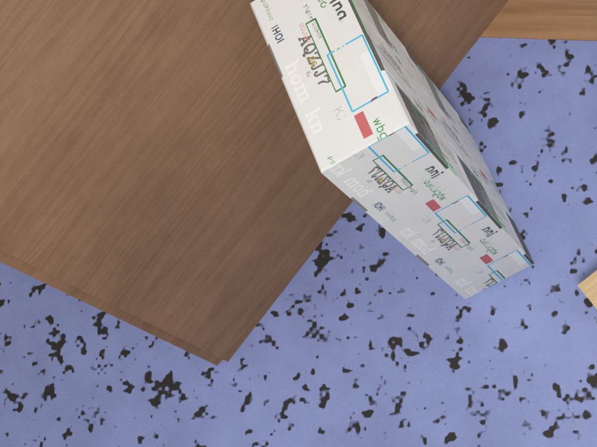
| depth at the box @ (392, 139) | 512 millimetres. |
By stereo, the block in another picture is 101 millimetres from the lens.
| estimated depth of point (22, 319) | 782 millimetres. |
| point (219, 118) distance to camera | 597 millimetres. |
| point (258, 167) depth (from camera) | 639 millimetres. |
